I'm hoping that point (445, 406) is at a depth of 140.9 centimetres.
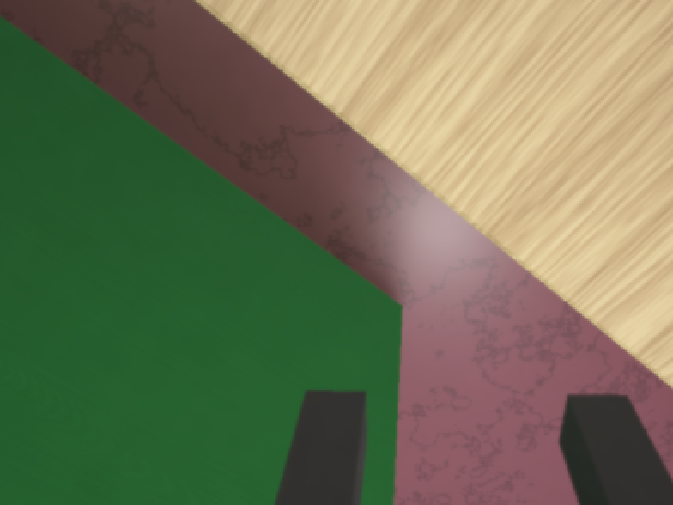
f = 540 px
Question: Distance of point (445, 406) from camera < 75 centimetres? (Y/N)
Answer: N.

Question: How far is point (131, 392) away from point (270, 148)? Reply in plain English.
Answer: The vector from point (131, 392) to point (270, 148) has a length of 47.6 centimetres.

